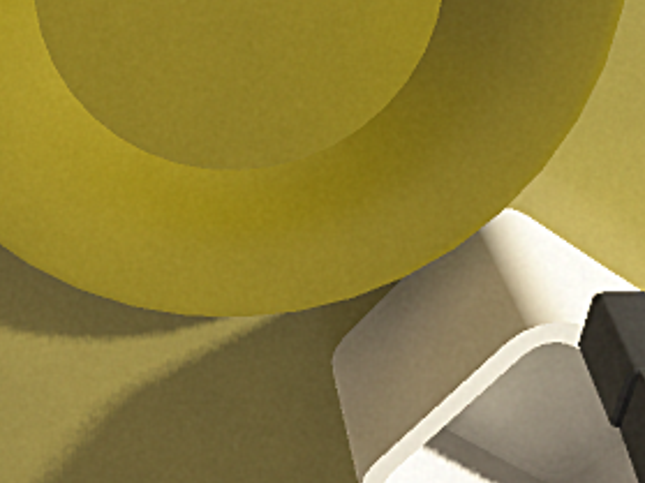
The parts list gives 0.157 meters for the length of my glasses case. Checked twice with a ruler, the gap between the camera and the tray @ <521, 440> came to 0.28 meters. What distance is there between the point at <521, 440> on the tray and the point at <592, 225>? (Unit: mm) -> 67 millimetres
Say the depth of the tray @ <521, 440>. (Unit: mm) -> 280 millimetres
